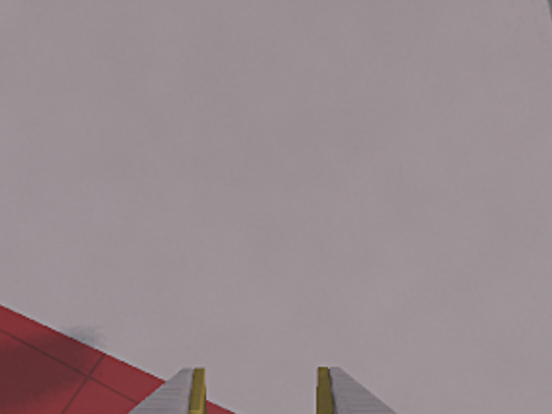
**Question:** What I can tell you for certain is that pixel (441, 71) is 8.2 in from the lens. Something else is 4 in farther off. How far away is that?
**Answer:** 12.2 in

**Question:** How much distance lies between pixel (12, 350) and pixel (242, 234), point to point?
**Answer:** 3 in

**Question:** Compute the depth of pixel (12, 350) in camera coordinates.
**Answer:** 9.3 in

